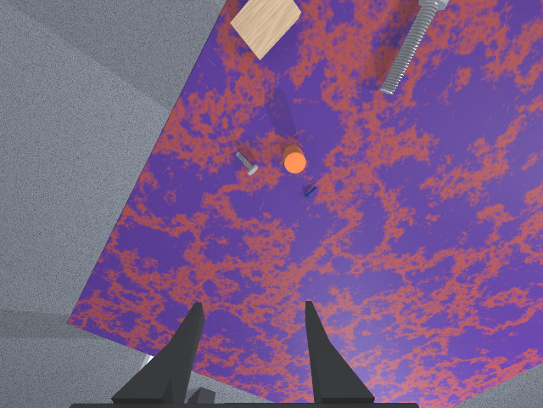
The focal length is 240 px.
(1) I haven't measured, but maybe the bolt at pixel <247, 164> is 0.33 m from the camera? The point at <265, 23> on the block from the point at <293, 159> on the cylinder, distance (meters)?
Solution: roughly 0.168 m
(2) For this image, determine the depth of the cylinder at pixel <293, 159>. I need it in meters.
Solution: roughly 0.352 m
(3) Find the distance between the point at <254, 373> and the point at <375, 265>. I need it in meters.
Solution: roughly 0.462 m
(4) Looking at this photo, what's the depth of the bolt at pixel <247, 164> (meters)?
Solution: roughly 0.388 m
